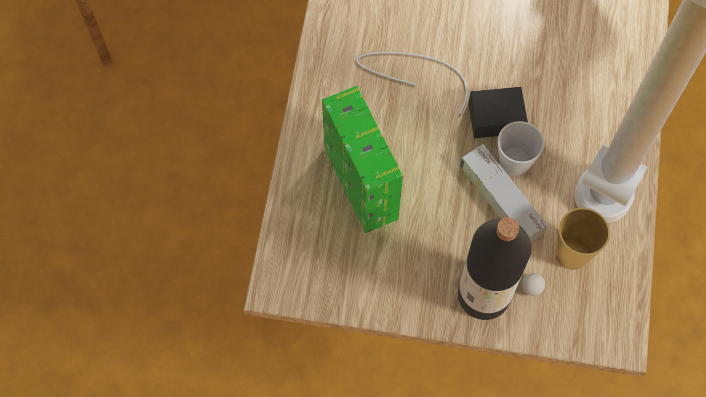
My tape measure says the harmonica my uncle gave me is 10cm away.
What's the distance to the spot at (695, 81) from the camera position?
283cm

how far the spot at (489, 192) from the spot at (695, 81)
119cm

